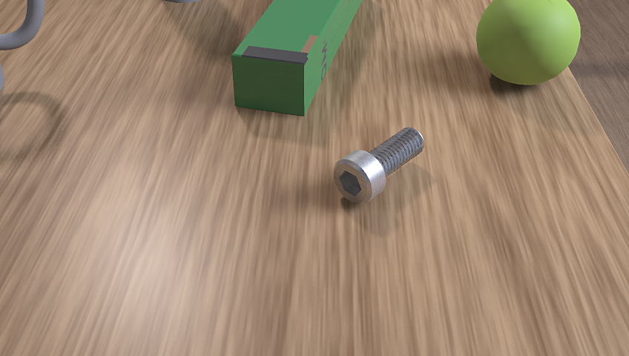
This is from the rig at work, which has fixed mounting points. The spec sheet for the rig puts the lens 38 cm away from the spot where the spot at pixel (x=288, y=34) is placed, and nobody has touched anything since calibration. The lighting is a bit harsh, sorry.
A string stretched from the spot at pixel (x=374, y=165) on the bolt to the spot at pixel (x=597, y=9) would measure 213 cm.
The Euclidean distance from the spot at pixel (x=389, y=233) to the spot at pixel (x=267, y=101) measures 12 cm.
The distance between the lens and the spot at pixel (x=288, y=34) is 38 cm.
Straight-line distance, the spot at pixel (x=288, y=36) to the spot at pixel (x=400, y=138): 10 cm.
